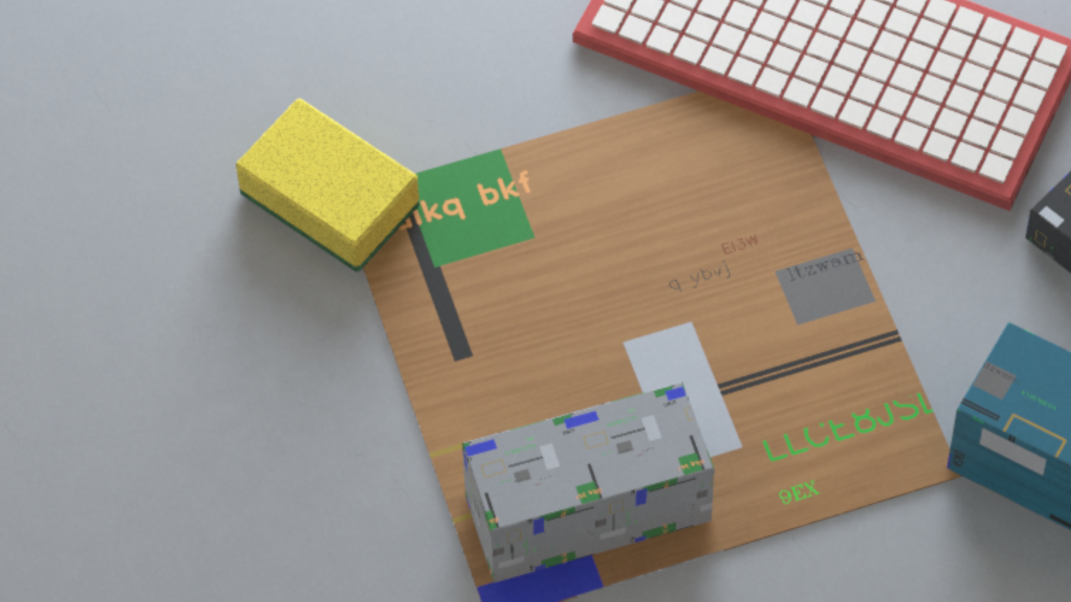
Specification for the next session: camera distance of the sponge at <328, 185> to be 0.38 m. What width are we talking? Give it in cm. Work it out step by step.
Distance from the camera ~ 231.4 cm
Endpoints: (296, 230), (358, 138)
Size in the image = sqrt((358 - 296)**2 + (230 - 138)**2) = 111 px
Focal length ~ 3750 px
Real size = distance from the camera * size in the image / focal length = 231.4 * 111 / 3750 = 6.8 cm
